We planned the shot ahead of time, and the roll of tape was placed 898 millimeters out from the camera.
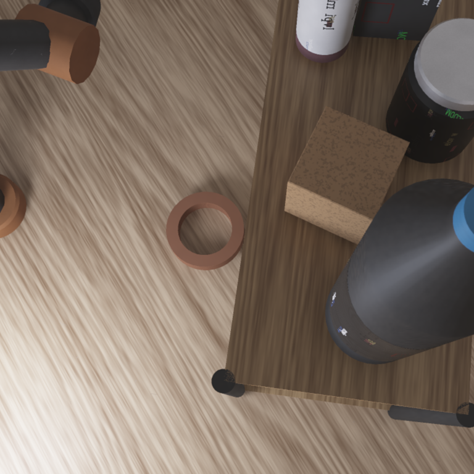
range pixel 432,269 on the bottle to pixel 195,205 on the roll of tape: 622 millimeters
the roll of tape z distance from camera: 898 millimeters
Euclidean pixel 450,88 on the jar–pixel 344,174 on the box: 105 millimeters
